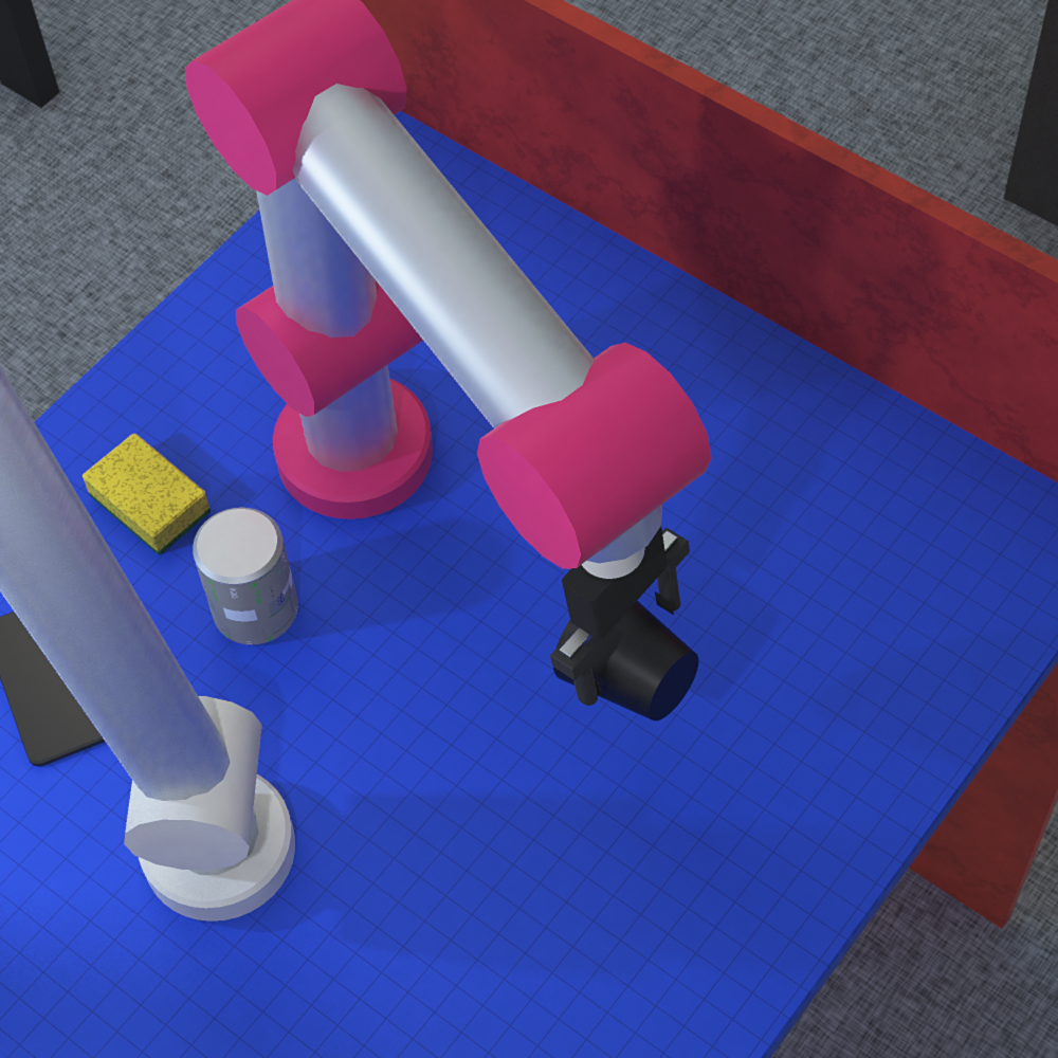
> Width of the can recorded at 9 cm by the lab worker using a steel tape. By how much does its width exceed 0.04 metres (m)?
That comes to 0.05 metres.
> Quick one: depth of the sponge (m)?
Seen from the camera, the sponge lies at a depth of 2.36 metres.
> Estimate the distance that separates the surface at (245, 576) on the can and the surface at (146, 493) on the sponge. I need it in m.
Between the surface at (245, 576) on the can and the surface at (146, 493) on the sponge, the distance is 0.23 metres.
